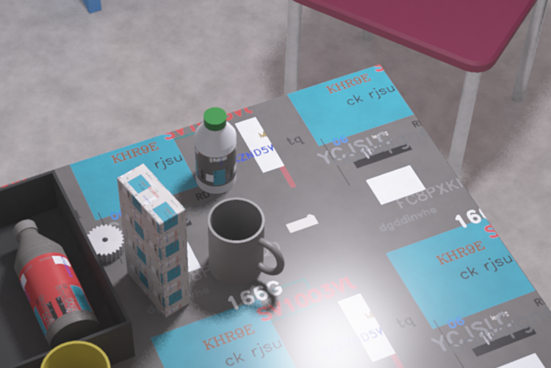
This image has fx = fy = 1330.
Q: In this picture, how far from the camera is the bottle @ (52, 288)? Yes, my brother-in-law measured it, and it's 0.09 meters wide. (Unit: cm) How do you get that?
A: Real span = 9.0 cm (given)
Edge pixels: (25, 292), (72, 270)
Span in pixels = √((72 - 25)² + (292 - 270)²) = 52 px
Distance from the camera = focal length · real span / span in pixels = 1330 · 9.0 / 52 = 230.2 cm
